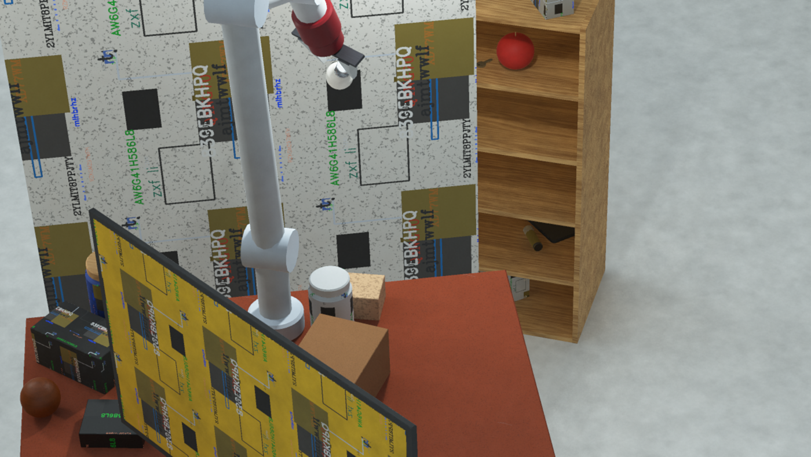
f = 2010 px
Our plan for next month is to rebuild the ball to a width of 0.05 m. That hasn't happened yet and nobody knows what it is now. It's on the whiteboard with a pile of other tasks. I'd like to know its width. 0.06 m
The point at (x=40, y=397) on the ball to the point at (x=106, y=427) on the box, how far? 0.11 m
